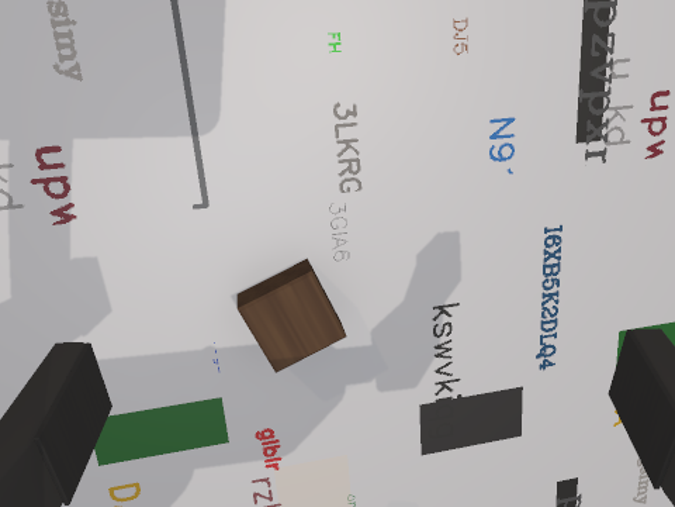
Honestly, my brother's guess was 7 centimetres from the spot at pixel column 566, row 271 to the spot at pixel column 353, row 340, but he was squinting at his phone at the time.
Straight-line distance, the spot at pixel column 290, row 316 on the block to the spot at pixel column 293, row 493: 8 centimetres.
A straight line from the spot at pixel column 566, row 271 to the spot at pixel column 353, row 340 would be 8 centimetres long.
